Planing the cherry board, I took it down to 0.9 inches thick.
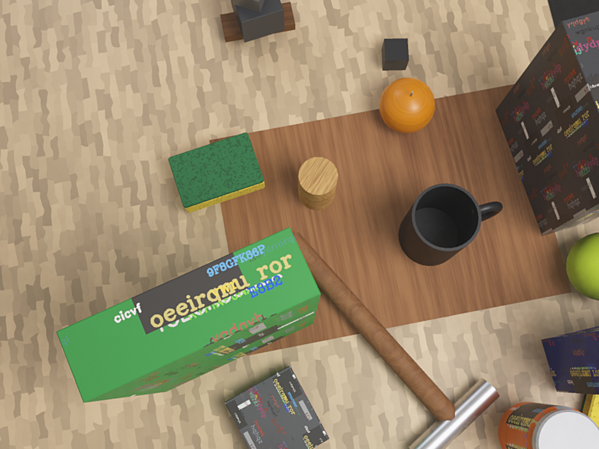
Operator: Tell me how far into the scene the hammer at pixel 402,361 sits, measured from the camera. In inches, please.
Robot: 30.1 inches.
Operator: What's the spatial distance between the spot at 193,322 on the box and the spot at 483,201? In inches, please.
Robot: Looks like 17.8 inches.
